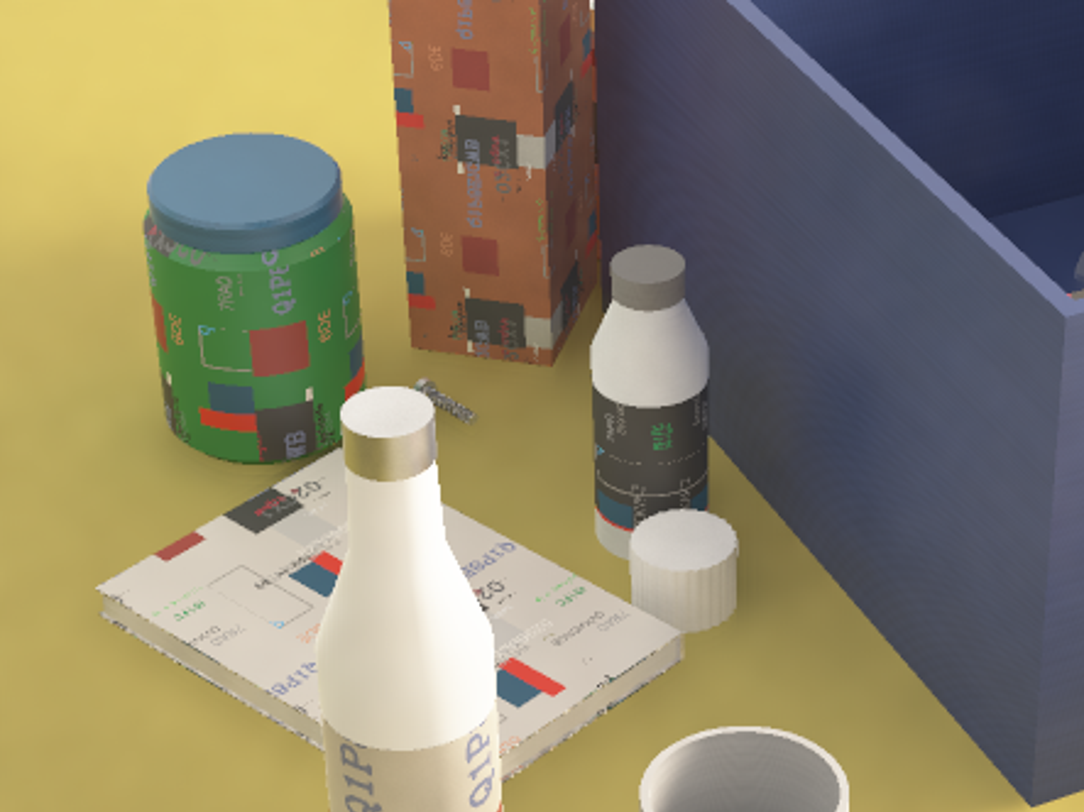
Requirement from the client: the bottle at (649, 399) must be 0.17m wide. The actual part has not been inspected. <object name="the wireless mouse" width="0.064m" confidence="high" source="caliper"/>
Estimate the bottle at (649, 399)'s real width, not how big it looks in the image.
about 0.05m
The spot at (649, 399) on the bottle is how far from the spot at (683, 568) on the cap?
about 0.07m
